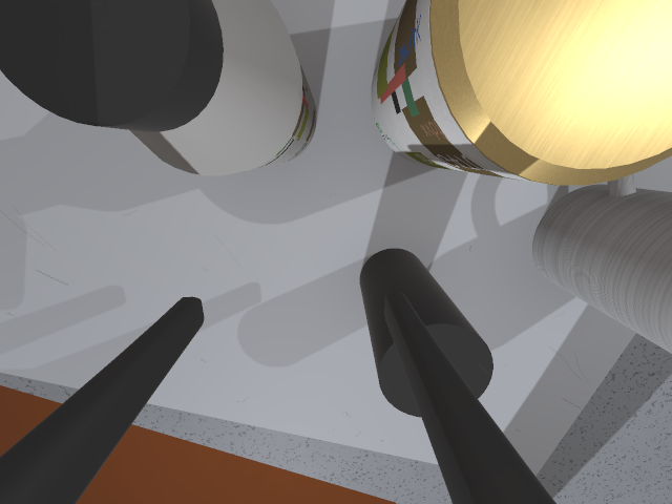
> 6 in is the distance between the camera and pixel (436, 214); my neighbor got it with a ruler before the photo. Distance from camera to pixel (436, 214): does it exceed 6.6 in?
No
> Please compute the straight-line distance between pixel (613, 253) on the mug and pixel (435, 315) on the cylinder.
Roughly 3.1 in
